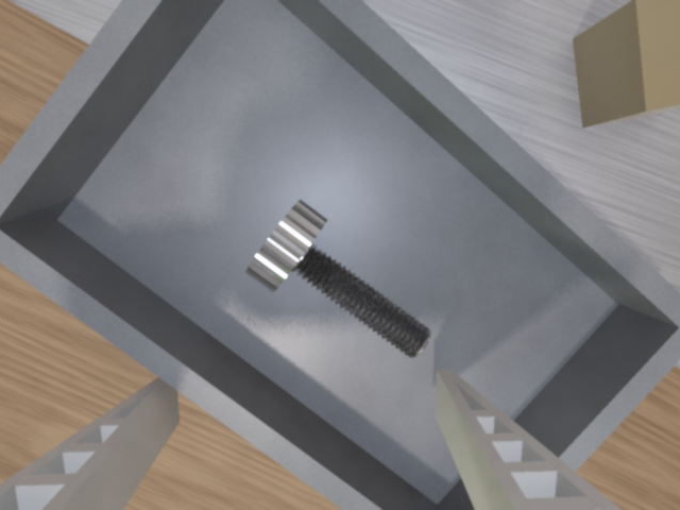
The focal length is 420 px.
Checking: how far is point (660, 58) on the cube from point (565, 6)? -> 0.042 metres
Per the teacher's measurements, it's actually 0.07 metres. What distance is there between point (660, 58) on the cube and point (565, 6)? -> 0.07 metres
